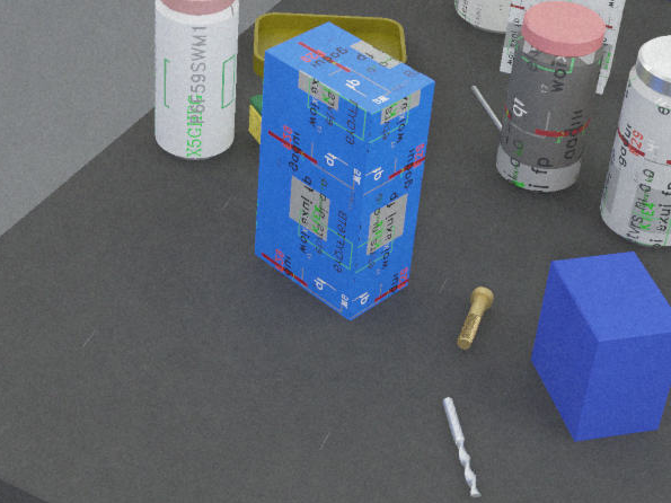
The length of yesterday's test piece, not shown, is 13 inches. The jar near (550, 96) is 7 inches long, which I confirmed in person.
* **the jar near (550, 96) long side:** 7 inches
